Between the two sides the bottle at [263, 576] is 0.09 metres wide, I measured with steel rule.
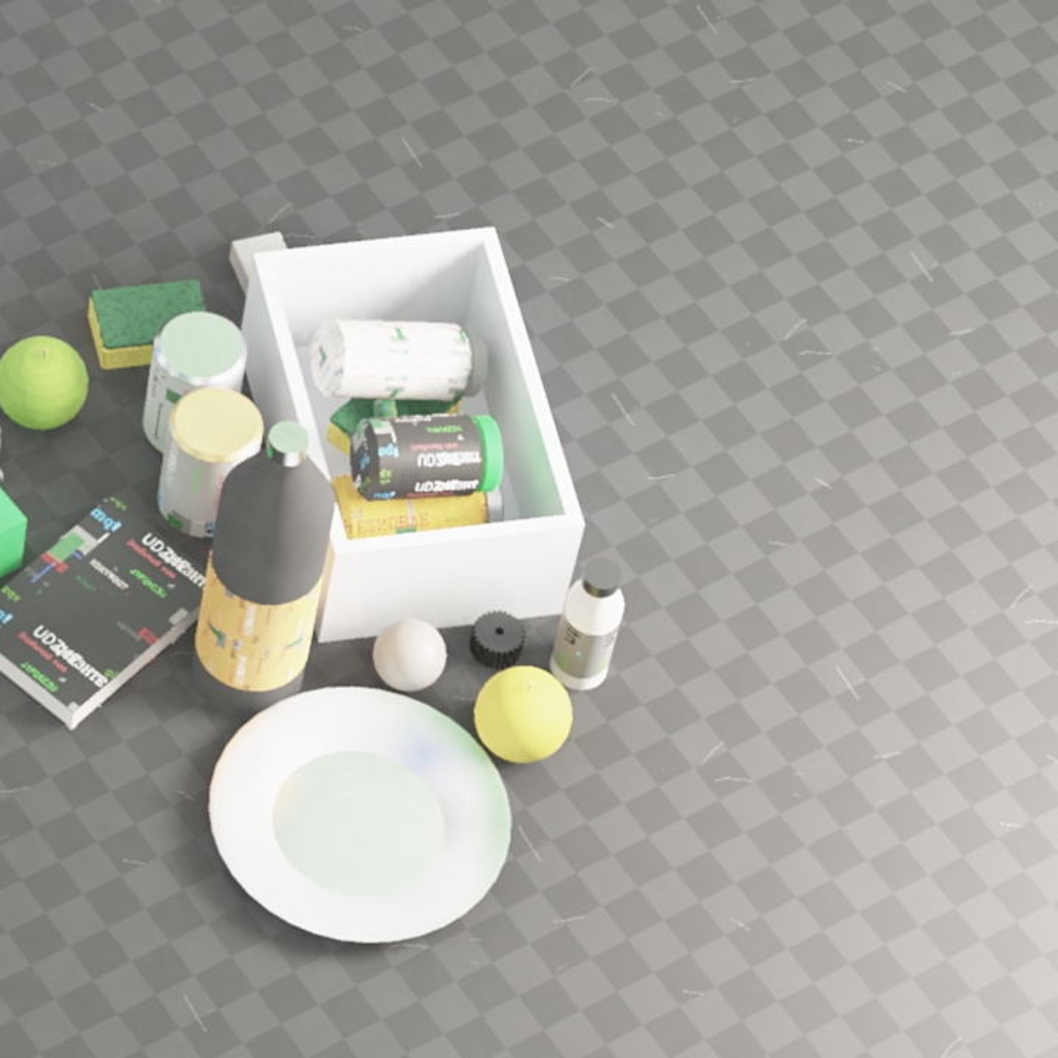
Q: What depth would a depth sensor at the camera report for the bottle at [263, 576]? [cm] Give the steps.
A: True size = 9.0 cm, as given
Opposite edges: (209, 559), (321, 580)
Apparent size = sqrt((321 - 209)^2 + (580 - 559)^2) = 114 px
Focal length ≈ 5820 px
Depth = focal length * true size / apparent size = 5820 * 9.0 / 114 = 459.5 cm
